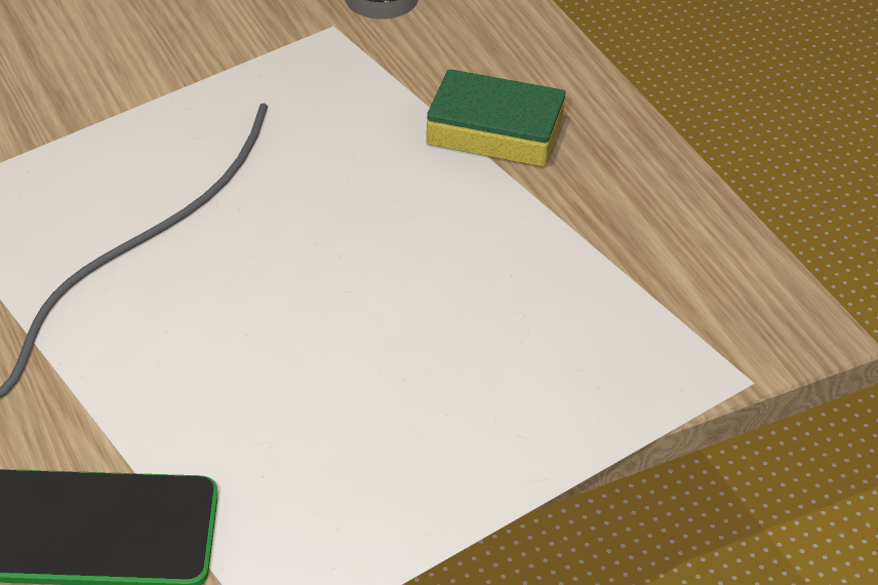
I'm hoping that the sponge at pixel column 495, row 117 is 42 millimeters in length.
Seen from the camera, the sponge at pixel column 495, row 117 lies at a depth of 1110 millimeters.
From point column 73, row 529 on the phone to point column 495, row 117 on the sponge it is 427 millimeters.
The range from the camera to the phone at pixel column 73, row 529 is 904 millimeters.
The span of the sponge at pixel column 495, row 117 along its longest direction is 90 millimeters.
